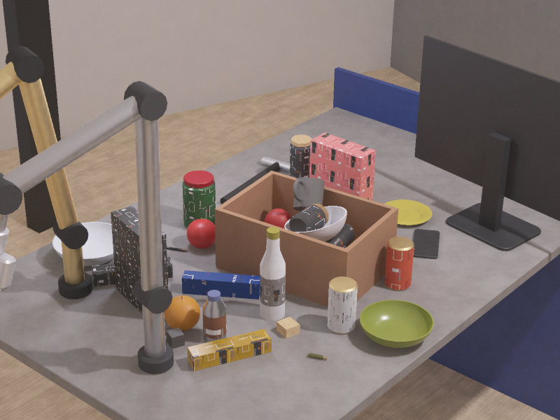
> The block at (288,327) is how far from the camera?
about 2.58 m
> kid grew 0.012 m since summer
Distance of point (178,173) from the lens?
about 5.17 m
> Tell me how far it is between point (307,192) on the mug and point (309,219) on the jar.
about 0.12 m
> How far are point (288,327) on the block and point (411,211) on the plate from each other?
about 0.7 m
